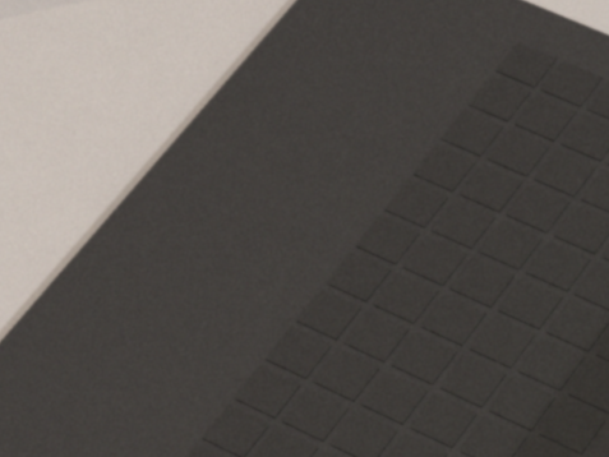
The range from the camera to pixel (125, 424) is 41.2 inches.
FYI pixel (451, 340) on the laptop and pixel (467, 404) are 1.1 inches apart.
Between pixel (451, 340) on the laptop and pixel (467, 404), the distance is 1.1 inches.
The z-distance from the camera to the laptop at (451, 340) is 43.3 inches.
